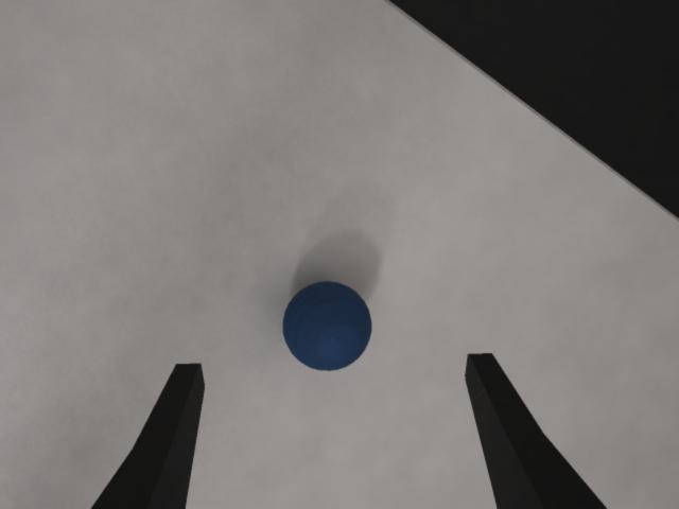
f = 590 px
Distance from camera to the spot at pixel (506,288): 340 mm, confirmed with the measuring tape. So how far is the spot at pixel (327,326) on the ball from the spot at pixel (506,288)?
126 mm
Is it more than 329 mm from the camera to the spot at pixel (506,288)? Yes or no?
yes
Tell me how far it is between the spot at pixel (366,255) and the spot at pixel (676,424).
276 mm
